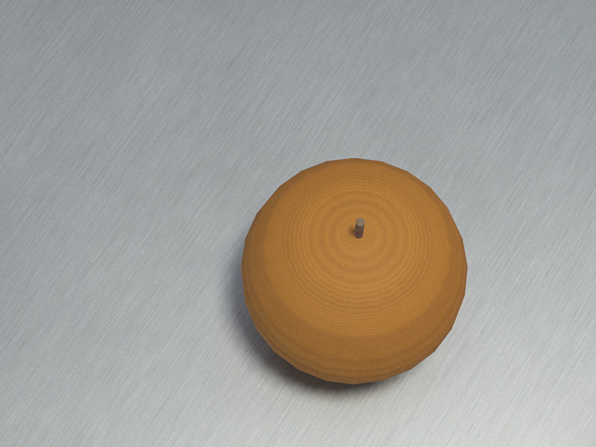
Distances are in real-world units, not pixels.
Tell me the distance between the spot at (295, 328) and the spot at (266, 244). 3 cm.
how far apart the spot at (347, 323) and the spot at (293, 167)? 9 cm.
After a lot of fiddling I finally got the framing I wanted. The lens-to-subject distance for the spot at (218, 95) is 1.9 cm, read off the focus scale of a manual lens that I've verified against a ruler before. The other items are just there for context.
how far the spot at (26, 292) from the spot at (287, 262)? 10 cm.
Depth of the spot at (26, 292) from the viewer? 52 cm.
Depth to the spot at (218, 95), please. About 55 cm, going by the photo. Is 1.9 cm a typo?
